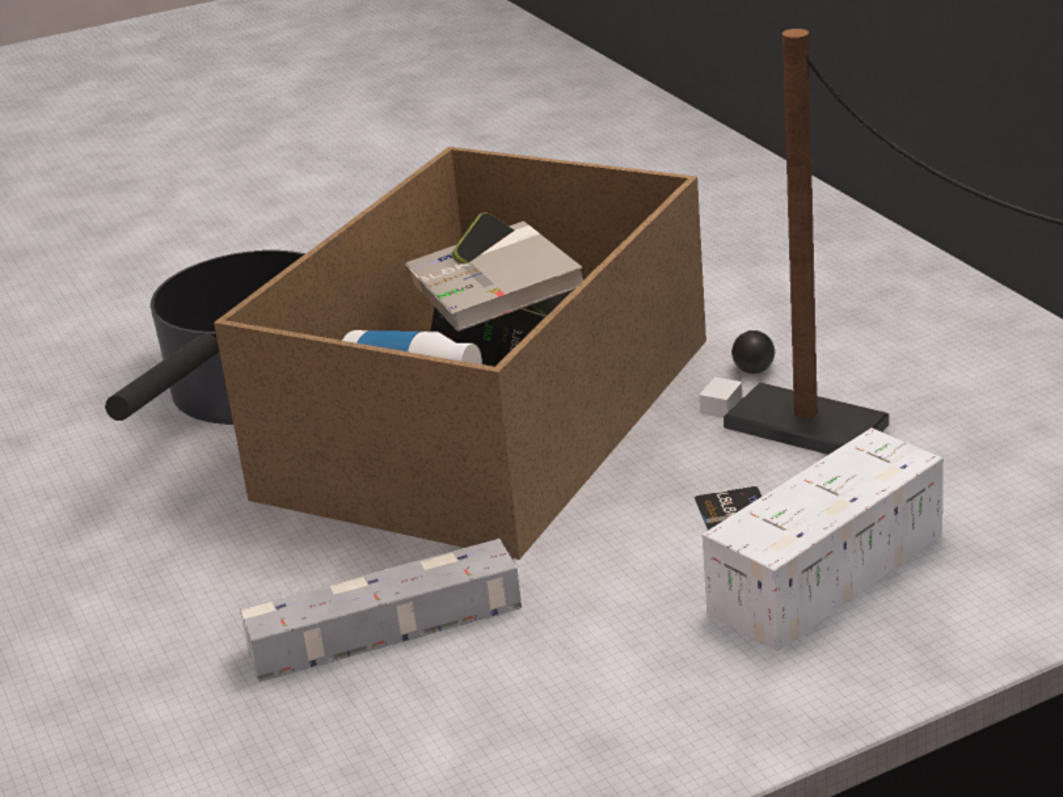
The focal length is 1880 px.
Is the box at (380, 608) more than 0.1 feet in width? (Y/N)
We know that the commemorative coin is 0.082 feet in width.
Y

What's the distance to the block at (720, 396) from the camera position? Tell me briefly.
The z-distance from the camera to the block at (720, 396) is 5.4 feet.

